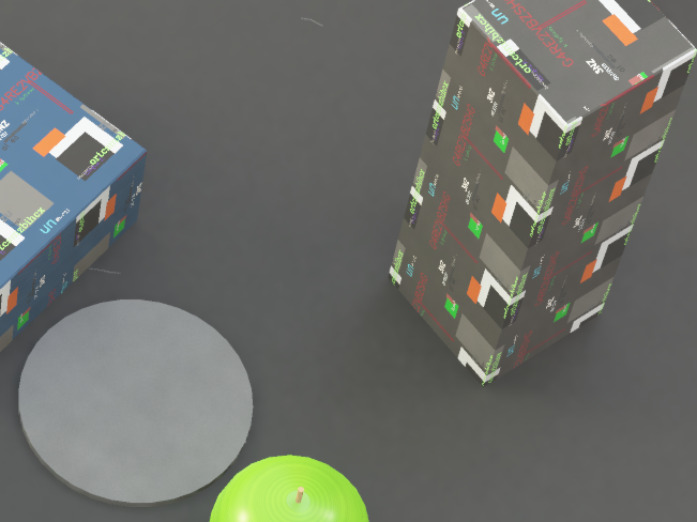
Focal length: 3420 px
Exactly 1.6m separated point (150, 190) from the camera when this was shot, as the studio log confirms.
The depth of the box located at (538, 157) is 1.42m.
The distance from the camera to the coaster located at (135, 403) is 1.53m.
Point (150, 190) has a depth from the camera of 1.6m.
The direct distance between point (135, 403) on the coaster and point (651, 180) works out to 0.28m.
